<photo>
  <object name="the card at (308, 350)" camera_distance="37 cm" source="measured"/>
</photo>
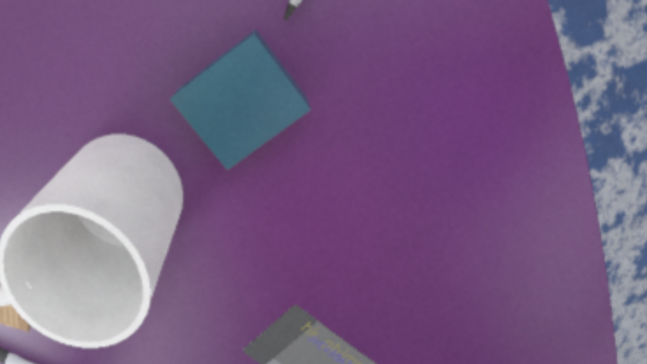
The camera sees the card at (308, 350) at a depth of 37 cm.
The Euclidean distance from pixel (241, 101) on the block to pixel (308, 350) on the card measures 18.7 cm.
